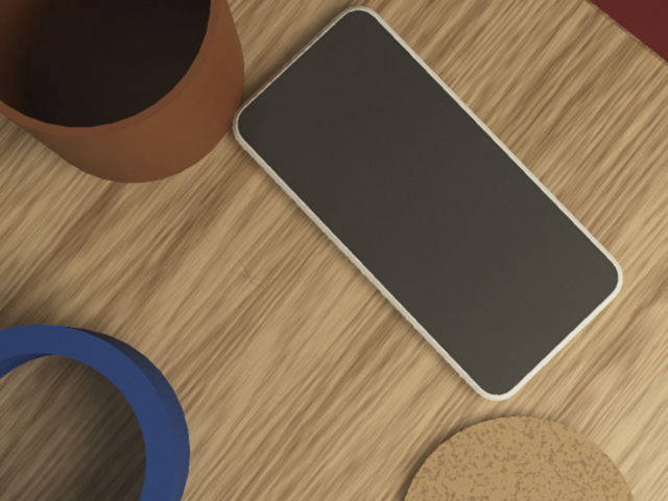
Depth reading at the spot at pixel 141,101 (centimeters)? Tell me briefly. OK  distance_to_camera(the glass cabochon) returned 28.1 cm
Estimated at 53.4 cm.

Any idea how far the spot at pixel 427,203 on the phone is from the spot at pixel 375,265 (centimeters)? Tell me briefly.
About 3.1 cm, straight-line.

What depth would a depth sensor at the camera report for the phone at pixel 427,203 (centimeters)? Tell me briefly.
Roughly 52.6 cm.

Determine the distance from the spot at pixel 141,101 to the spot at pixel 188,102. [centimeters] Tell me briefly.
9.5 cm or so.

